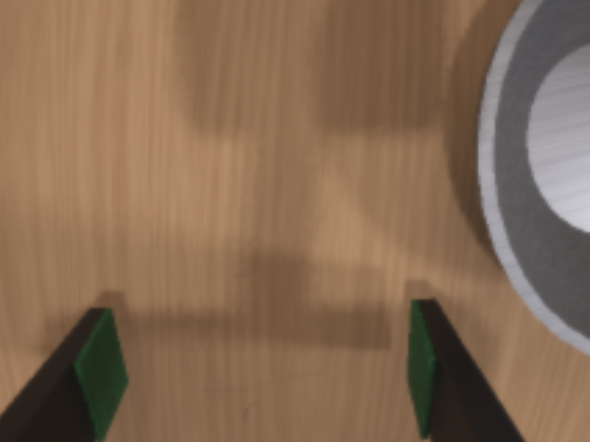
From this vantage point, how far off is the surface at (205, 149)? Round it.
14 cm
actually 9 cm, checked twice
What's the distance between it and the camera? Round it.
9 cm
